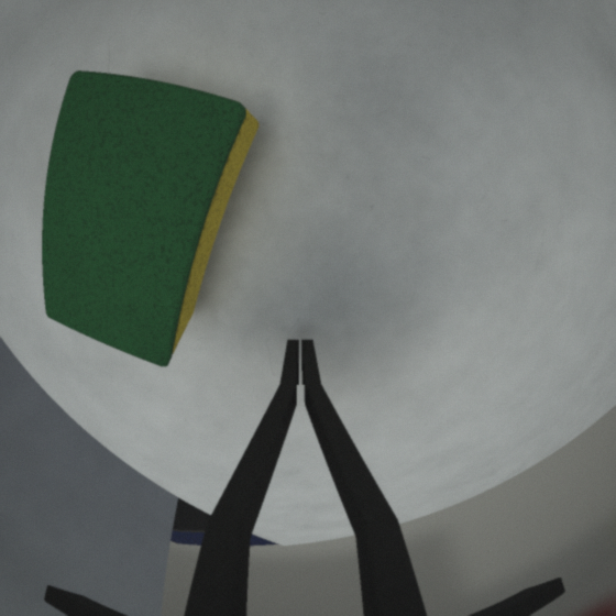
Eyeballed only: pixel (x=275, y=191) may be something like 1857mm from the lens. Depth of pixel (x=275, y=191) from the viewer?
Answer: 107mm.
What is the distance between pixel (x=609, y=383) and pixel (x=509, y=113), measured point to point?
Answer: 429mm.
